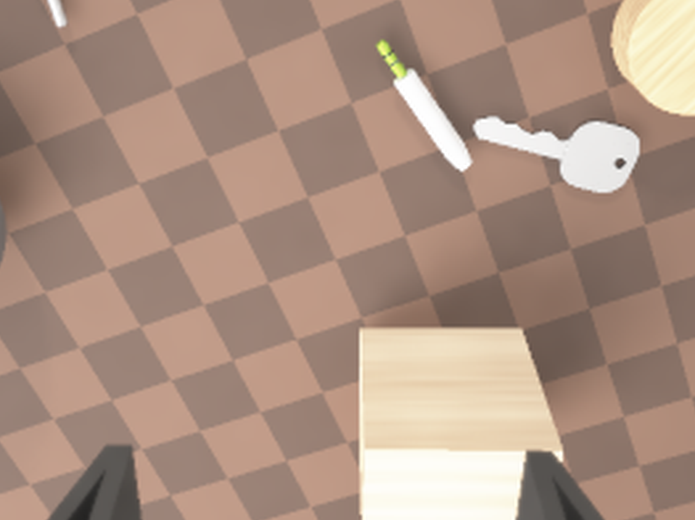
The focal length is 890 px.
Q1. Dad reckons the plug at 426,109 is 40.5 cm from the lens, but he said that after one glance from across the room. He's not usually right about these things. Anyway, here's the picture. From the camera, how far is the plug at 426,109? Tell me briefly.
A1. Around 29.5 cm.

